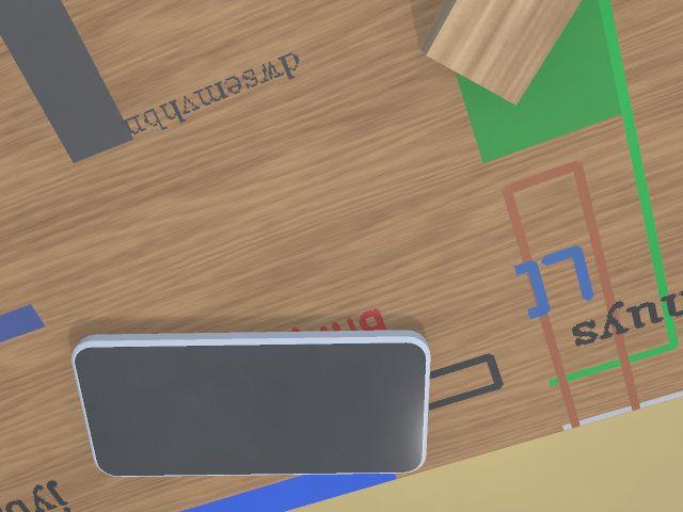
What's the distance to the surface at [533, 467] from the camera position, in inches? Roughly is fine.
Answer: ~45 inches
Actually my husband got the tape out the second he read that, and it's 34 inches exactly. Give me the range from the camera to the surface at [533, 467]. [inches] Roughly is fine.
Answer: 34 inches
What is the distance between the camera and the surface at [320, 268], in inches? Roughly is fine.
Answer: ~7 inches
